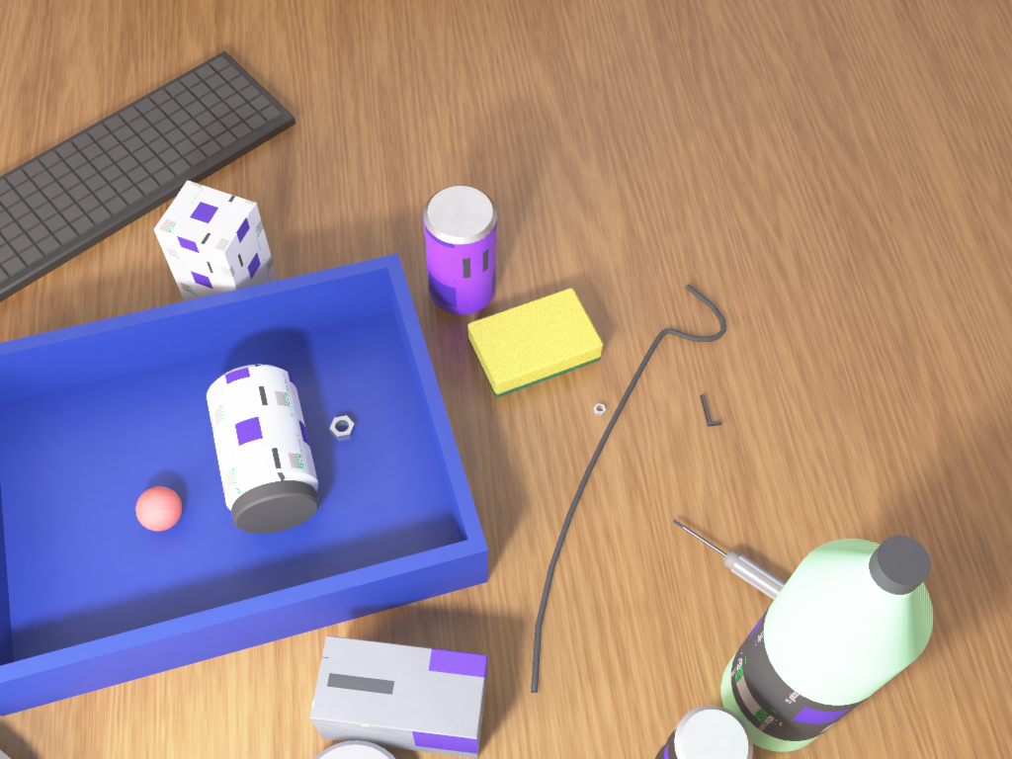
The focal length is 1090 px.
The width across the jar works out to 74 mm.
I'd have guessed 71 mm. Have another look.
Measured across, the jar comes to 74 mm.
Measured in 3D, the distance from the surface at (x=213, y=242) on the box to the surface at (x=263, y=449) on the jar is 193 mm.
